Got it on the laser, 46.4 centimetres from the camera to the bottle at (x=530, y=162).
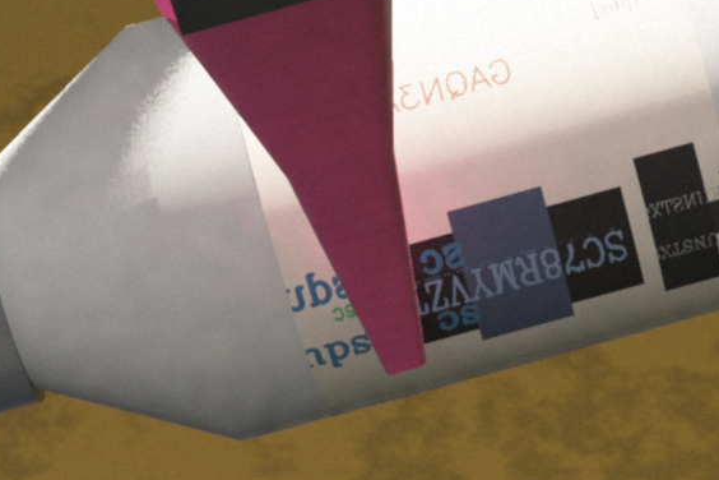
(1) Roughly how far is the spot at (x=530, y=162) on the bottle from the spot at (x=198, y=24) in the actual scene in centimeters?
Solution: 8 centimetres
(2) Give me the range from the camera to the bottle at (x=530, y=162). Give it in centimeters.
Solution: 46.4 centimetres
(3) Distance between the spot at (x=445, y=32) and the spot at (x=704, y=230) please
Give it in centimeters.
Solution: 3.8 centimetres
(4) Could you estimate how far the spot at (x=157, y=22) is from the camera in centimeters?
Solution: 48.4 centimetres
